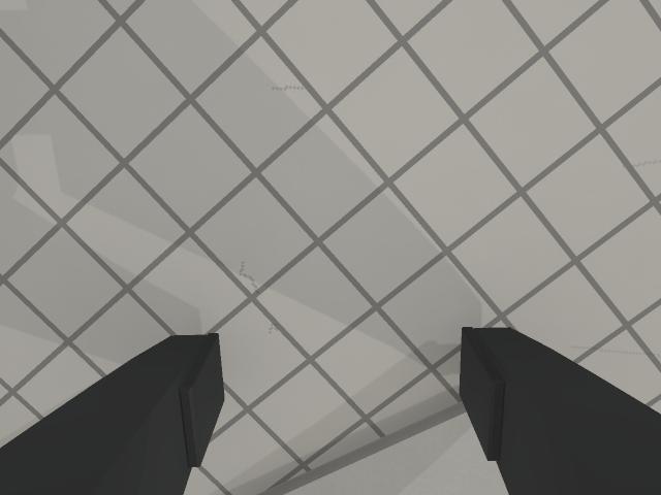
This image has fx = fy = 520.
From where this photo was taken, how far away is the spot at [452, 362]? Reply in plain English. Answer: The spot at [452, 362] sits about 12 cm away.
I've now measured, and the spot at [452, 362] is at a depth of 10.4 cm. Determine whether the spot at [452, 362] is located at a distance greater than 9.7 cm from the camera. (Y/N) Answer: Y.
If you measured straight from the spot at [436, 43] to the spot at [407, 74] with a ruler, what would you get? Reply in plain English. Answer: I get 0.7 cm.
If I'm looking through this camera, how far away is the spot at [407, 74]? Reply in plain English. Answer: The depth is 9.1 cm.
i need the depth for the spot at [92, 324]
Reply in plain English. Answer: 10.4 cm from the camera.
